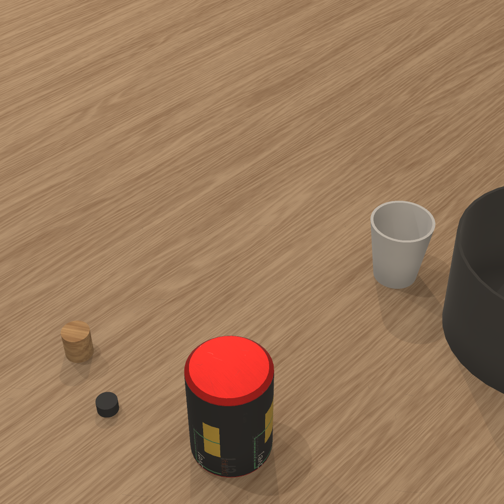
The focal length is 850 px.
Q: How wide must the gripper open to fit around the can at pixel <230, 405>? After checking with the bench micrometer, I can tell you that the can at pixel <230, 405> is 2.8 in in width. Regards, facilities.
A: 2.8 in.
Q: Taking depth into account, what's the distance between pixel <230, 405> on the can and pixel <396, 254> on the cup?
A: 11.3 in.
